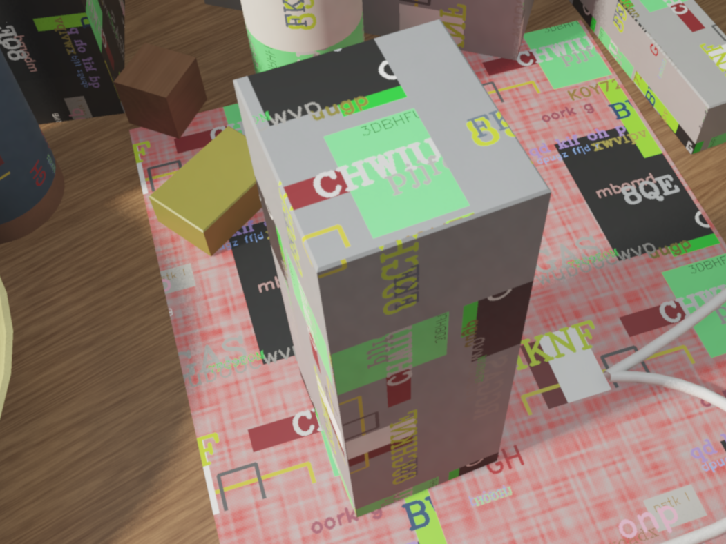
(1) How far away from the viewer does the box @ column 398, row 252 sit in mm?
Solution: 236
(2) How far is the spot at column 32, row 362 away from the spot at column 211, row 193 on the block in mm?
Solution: 118
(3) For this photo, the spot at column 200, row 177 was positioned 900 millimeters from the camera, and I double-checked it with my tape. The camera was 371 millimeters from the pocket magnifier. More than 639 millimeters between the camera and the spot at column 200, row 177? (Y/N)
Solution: Y
